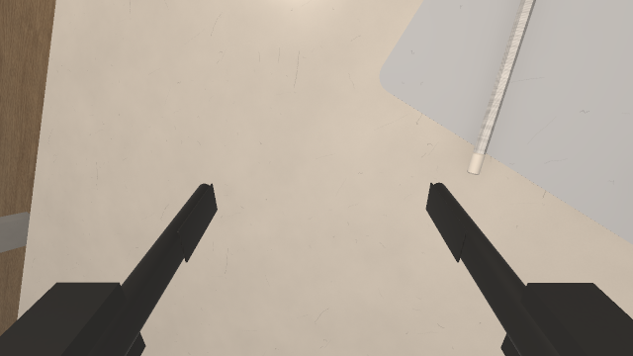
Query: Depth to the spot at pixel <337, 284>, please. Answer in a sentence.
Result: I'd estimate 25.5 centimetres.
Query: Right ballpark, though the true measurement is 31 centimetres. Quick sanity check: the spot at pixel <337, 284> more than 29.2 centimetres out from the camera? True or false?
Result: true
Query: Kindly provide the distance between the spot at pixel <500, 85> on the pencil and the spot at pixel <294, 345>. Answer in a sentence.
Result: I get 33.3 centimetres.
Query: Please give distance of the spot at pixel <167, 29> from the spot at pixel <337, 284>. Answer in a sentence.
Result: I get 34.3 centimetres.
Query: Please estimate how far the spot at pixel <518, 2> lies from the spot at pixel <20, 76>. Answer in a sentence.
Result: I get 268.9 centimetres.
